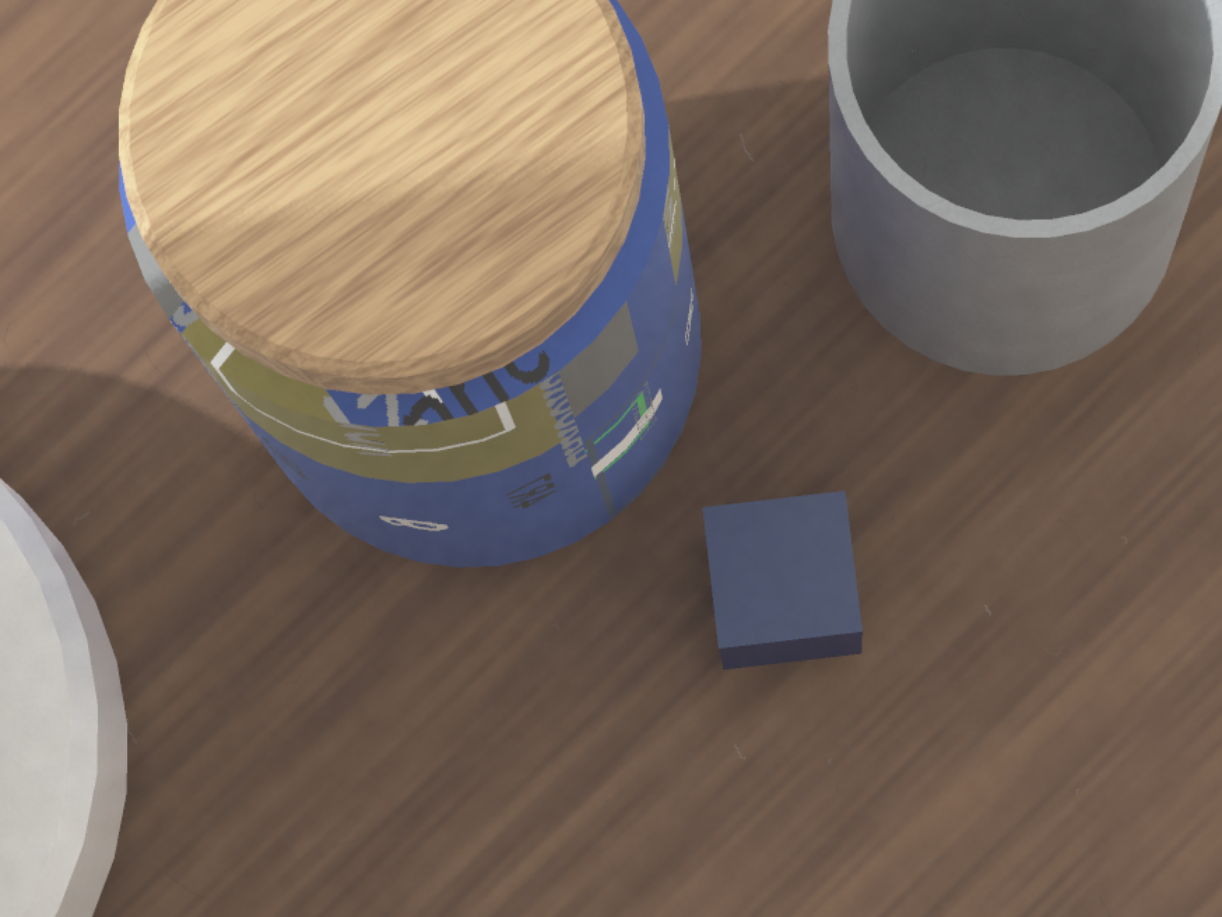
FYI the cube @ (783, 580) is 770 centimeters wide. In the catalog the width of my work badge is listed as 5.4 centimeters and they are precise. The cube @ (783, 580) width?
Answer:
I think there's been a mix-up: it looks like 2.6 centimeters, not 770 centimeters.
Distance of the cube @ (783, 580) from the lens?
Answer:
65.7 centimeters
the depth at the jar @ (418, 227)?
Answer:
54.3 centimeters
